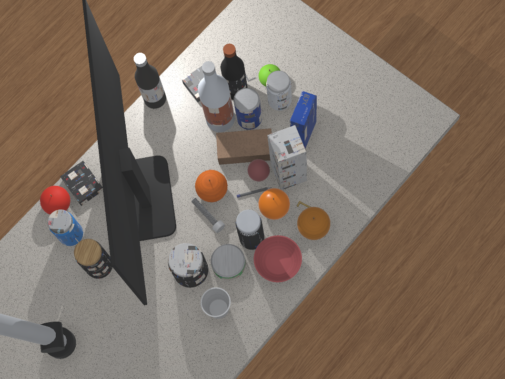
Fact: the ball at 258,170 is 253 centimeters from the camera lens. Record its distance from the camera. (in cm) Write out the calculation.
Distance ≈ 253.0 cm (your figure)
Answer: 253.0 cm
